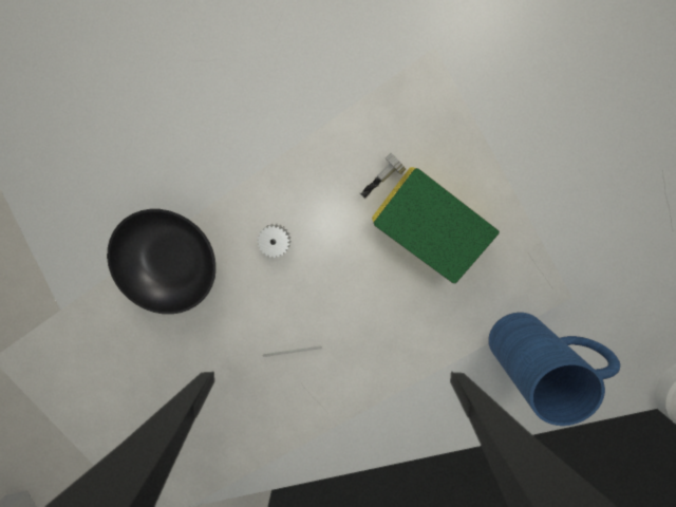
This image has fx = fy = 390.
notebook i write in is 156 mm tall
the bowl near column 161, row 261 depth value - 446 mm
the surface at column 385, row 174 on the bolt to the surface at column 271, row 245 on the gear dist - 143 mm
